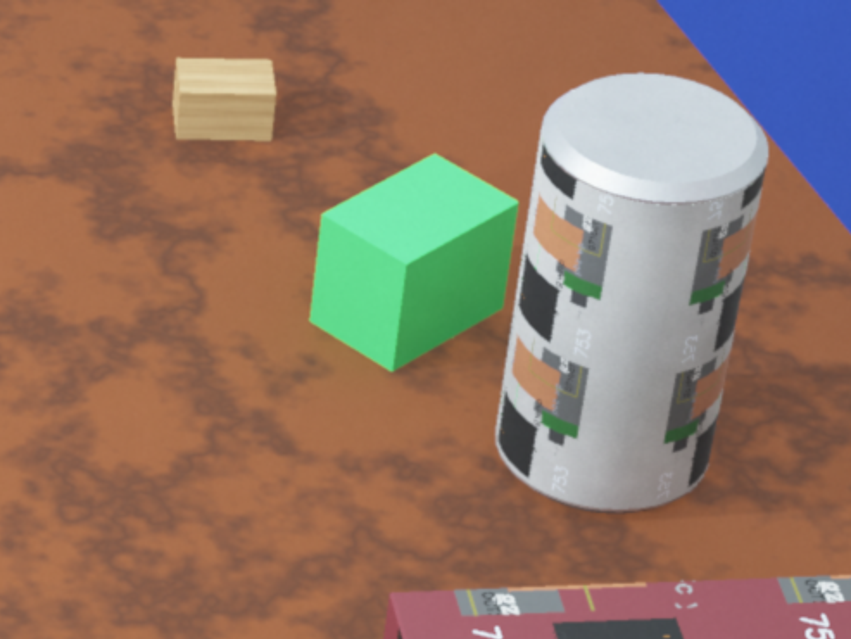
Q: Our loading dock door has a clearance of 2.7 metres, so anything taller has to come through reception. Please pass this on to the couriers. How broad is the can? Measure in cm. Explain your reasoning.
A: Depth ≈ 125.3 cm
Opposite edges: (520, 274), (736, 313)
Span in the image = √((736 - 520)² + (313 - 274)²) = 219 px
Focal length ≈ 4200 px
True span = depth · span in the image / focal length = 125.3 · 219 / 4200 = 6.5 cm
